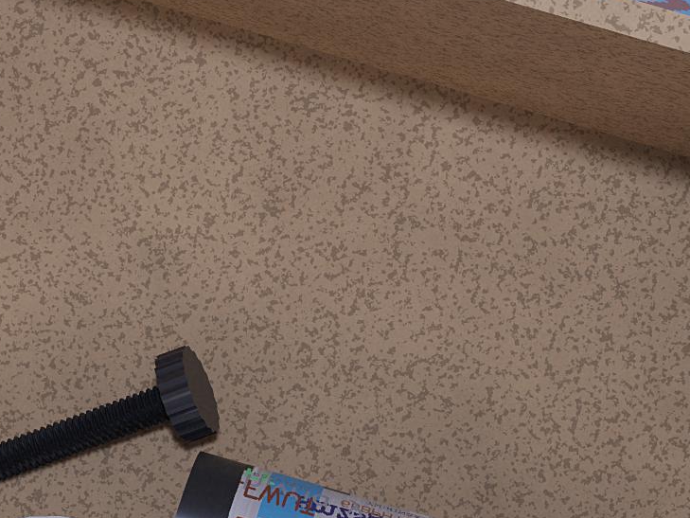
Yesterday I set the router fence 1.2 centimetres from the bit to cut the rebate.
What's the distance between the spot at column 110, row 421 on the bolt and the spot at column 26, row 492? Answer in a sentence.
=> They're about 4 centimetres apart.
